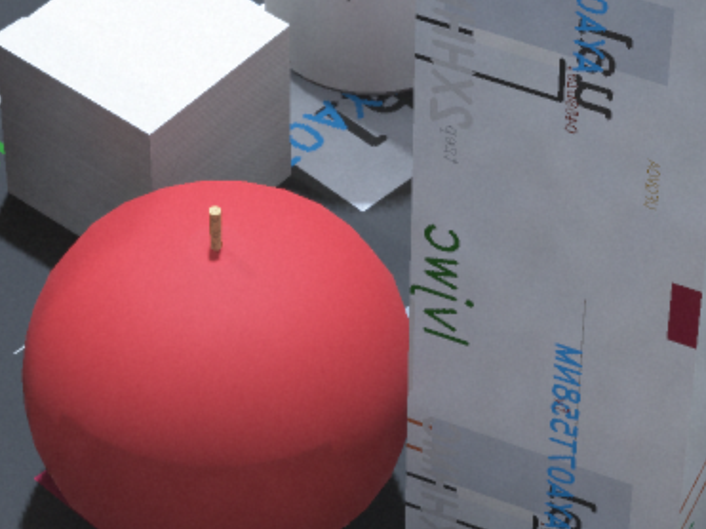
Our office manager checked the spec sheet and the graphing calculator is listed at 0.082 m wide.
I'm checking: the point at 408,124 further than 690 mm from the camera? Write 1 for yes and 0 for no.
1
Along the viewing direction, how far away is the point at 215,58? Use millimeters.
approx. 828 mm
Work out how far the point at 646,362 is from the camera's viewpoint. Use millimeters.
approx. 704 mm
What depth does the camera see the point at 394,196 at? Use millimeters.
approx. 865 mm
